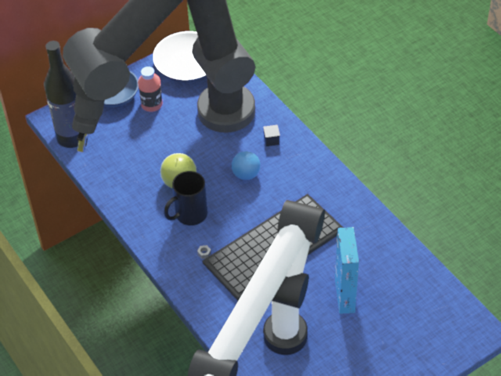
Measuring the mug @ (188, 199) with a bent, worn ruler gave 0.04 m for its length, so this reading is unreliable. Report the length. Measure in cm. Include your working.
Depth ≈ 264.6 cm
Edge pixels: (182, 223), (196, 172)
Size in the image = √((196 − 182)² + (223 − 172)²) = 53 px
Focal length ≈ 1180 px
Physical size = depth × size in the image ÷ focal length = 264.6 × 53 ÷ 1180 = 11.9 cm
